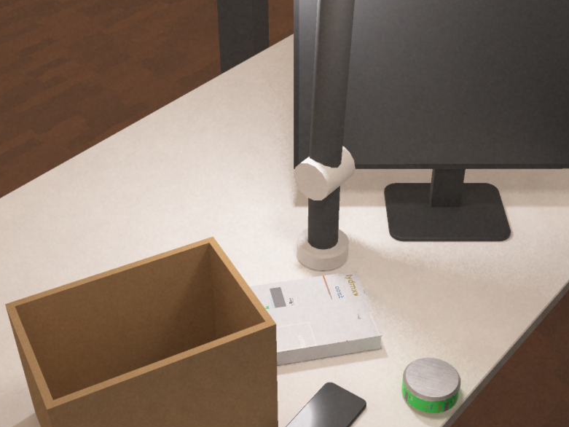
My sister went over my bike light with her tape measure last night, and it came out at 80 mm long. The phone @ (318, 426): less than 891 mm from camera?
no
